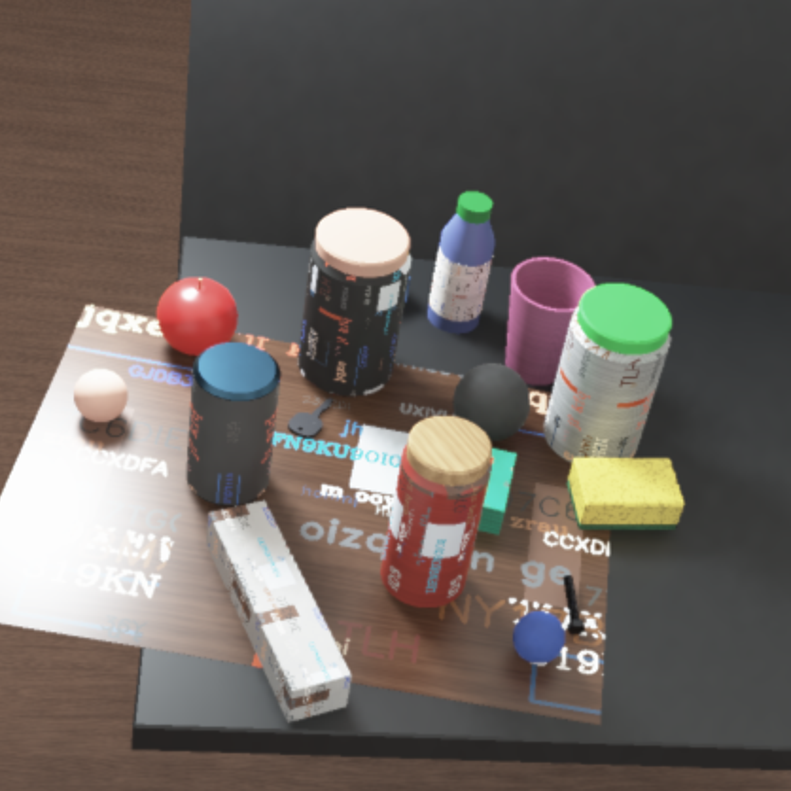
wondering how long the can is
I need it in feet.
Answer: 0.4
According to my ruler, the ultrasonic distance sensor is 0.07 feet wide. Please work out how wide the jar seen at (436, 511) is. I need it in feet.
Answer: 0.2
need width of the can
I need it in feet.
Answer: 0.2
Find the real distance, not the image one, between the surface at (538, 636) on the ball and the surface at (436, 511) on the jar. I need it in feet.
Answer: 0.4
